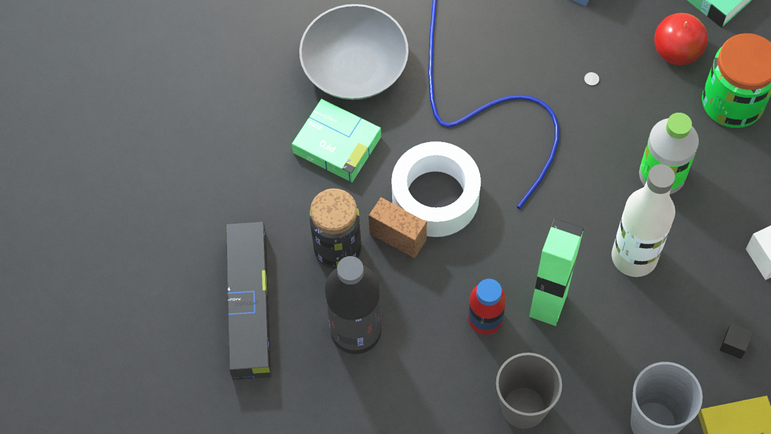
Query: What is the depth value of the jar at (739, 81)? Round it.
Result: 6 ft.
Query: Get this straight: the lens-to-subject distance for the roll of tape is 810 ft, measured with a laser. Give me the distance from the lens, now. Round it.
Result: Roughly 7 ft. The 810 ft figure must have the wrong number or unit.
